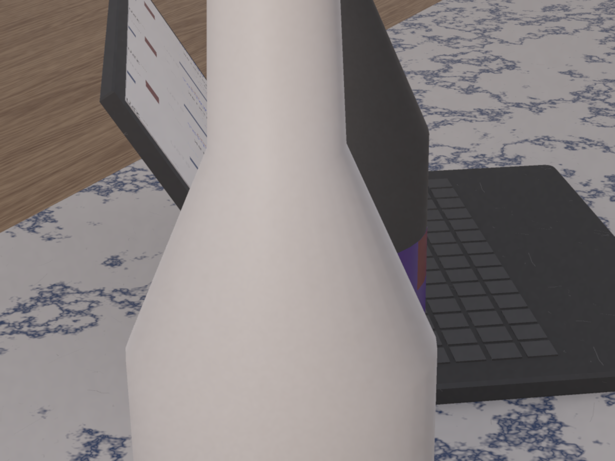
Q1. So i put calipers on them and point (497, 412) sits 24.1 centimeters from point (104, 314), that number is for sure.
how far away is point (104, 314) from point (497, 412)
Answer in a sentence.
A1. I'll go with the given 24.1 centimeters.

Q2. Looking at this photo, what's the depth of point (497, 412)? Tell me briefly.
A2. 64.4 centimeters from the camera.

